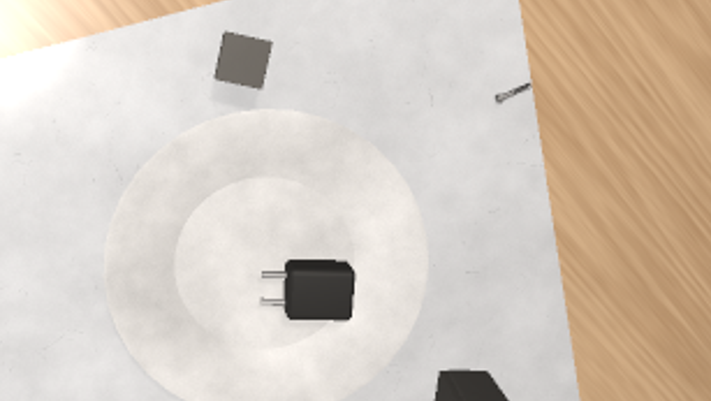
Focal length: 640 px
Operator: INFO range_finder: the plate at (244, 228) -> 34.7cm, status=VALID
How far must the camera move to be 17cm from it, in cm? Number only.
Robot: 17.7
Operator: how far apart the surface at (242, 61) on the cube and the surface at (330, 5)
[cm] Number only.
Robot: 6
